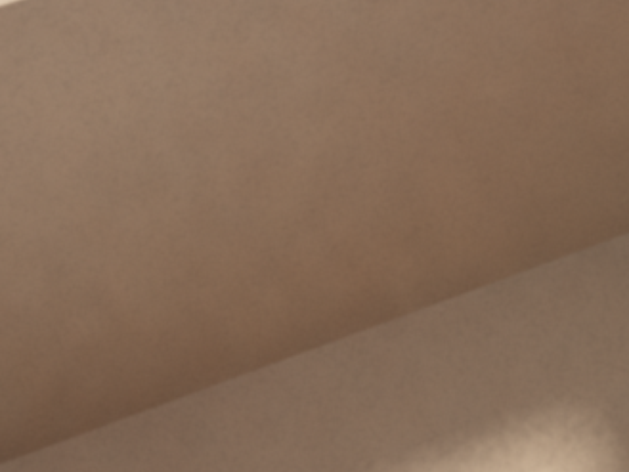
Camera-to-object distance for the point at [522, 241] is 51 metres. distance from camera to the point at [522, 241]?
That 51 metres doesn't fit this picture. I'd estimate 0.44 metres.

